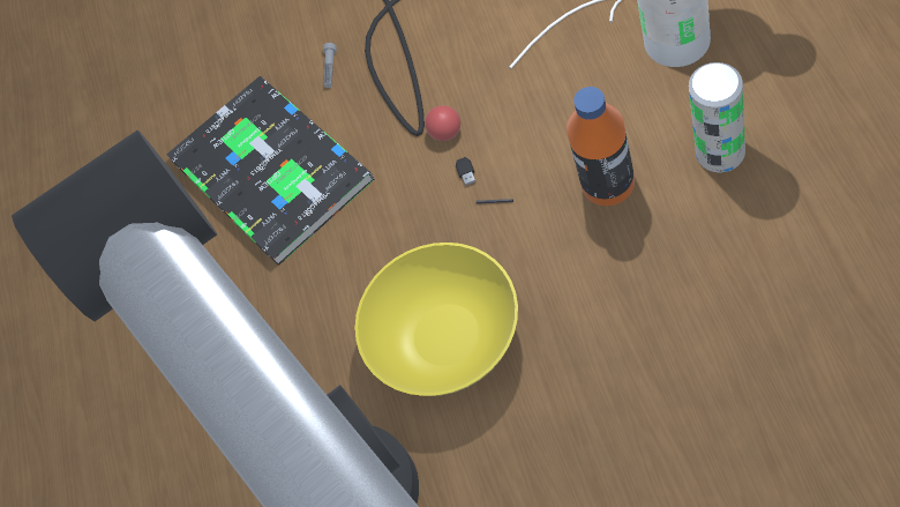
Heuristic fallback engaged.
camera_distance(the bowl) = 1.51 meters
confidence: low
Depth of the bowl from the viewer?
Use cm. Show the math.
Physical size ≈ 16.3 cm
Opposite edges: (355, 319), (516, 319)
Apparent size = 516 − 355 = 161 px
Focal length ≈ 1240 px
Distance = focal length × physical size ÷ apparent size = 1240 × 16.3 ÷ 161 = 125.5 cm
